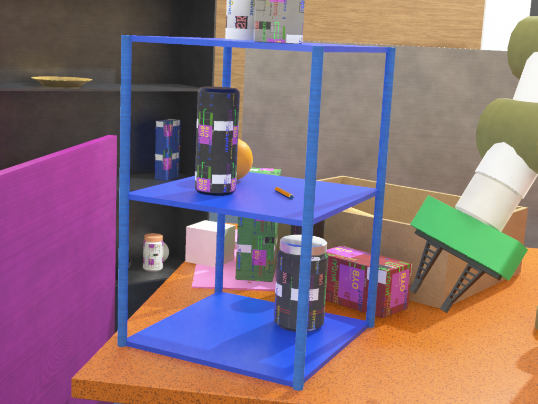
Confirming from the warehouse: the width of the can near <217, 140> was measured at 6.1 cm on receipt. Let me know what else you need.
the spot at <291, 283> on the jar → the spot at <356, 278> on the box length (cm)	19.2
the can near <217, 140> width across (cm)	6.1
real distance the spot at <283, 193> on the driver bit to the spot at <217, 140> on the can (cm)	13.2
